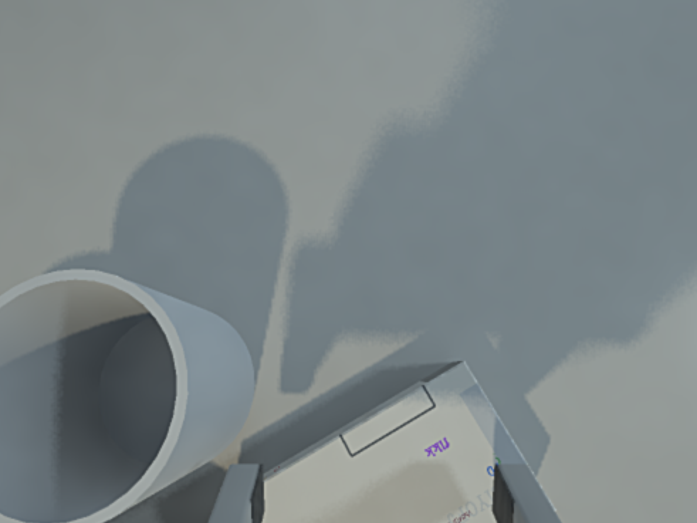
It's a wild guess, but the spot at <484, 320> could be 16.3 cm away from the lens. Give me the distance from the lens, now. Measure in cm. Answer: 21.5
